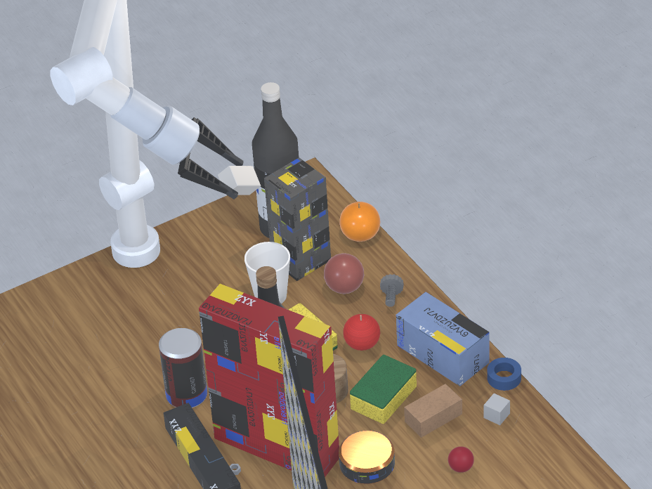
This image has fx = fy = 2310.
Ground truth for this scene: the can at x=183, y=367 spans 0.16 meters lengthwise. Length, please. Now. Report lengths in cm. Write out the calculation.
Real size ≈ 16.0 cm, as given
No estimate is needed, so the answer is 16.0 cm.
